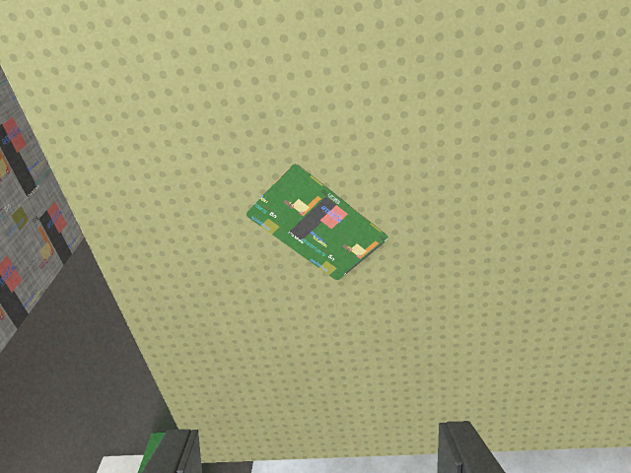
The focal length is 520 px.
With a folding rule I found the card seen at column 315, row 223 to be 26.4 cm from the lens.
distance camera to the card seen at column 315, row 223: 26.4 cm
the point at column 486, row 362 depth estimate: 31.7 cm
